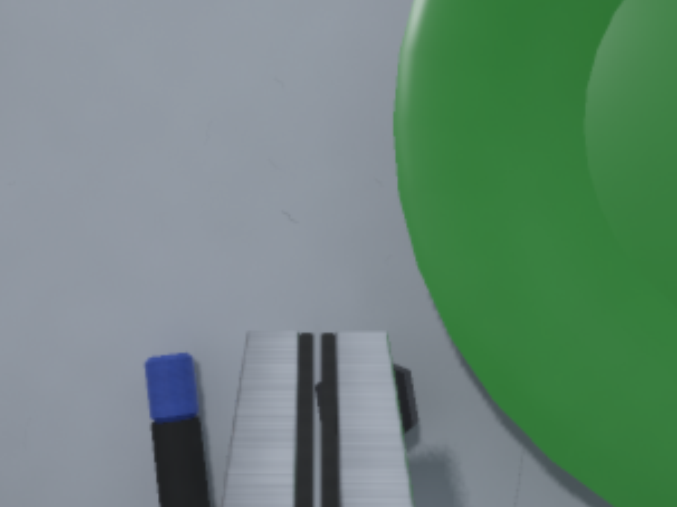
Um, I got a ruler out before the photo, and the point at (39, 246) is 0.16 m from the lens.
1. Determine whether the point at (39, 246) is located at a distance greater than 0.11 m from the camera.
yes
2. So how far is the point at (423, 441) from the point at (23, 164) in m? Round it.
0.08 m
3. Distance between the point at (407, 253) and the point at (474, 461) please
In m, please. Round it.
0.03 m
